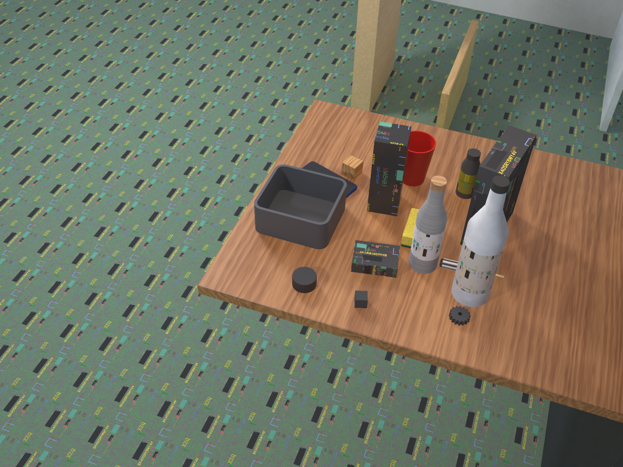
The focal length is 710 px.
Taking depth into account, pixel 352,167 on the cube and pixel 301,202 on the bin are 0.15 m apart.
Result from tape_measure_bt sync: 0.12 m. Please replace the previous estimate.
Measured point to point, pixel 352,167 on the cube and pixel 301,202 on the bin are 0.12 m apart.
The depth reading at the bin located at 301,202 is 1.29 m.
